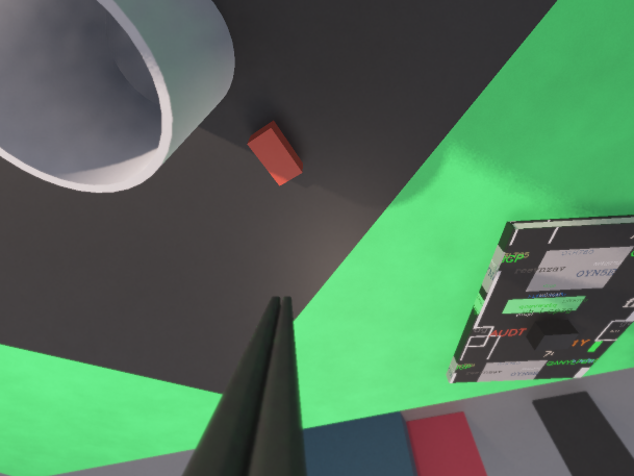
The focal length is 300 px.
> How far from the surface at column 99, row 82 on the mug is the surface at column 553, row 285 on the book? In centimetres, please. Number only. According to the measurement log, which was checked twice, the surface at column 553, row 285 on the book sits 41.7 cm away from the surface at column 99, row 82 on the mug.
41.7
